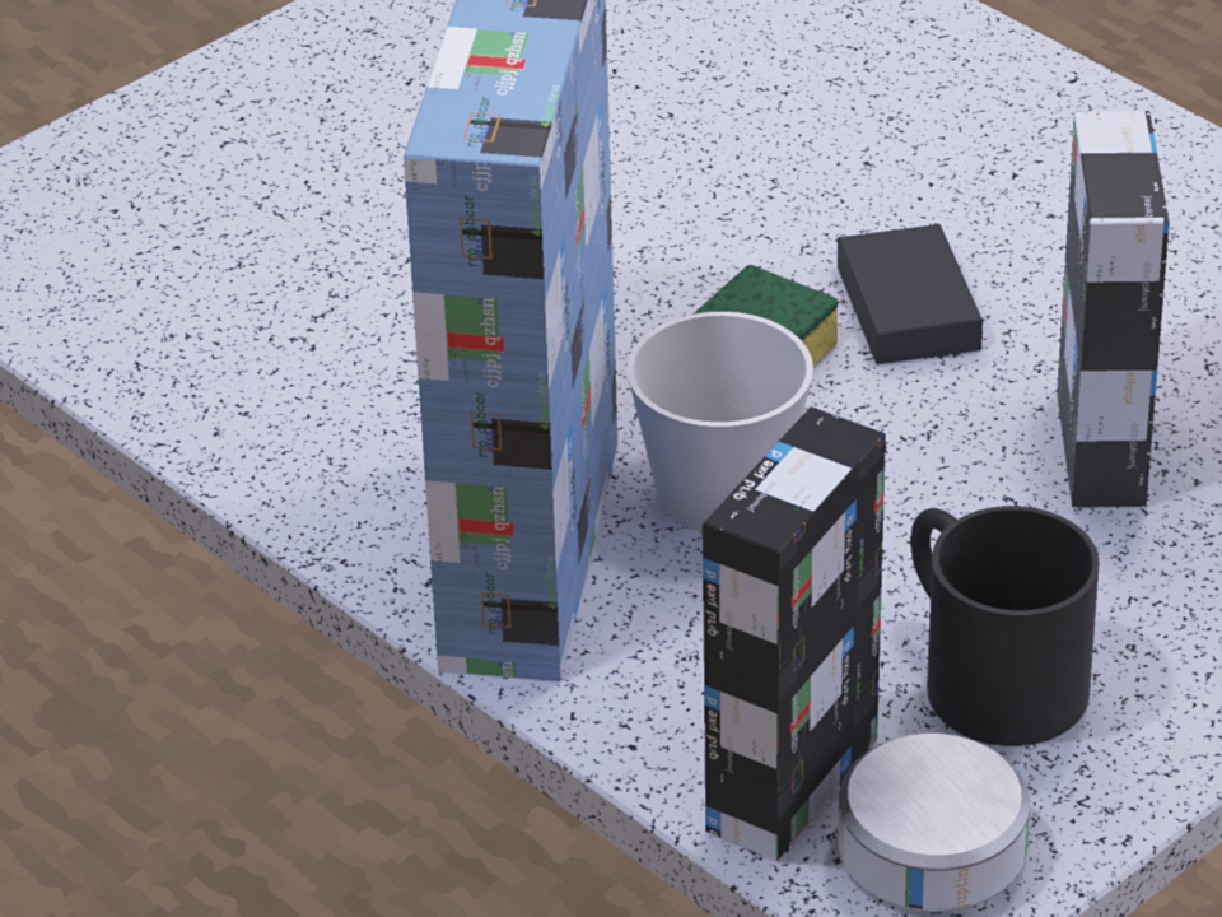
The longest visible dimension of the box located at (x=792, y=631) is 20 centimeters.
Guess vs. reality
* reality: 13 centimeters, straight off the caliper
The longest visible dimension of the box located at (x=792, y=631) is 13 centimeters.
